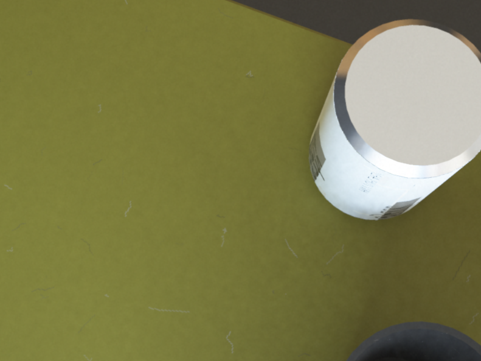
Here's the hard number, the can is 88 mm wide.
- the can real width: 88 mm
